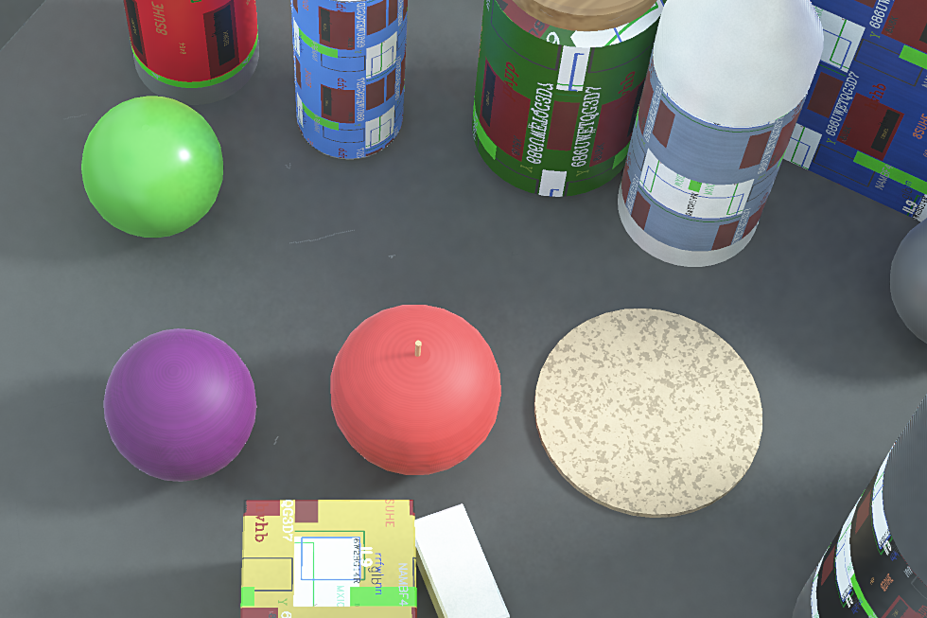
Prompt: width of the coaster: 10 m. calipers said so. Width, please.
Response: That 10 m doesn't fit this picture. I'd estimate 10.2 centimetres.

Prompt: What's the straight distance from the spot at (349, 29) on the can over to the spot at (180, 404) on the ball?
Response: 18.1 centimetres.

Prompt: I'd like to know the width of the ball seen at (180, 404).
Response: 6.5 centimetres.

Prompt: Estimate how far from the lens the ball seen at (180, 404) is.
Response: 76.3 centimetres.

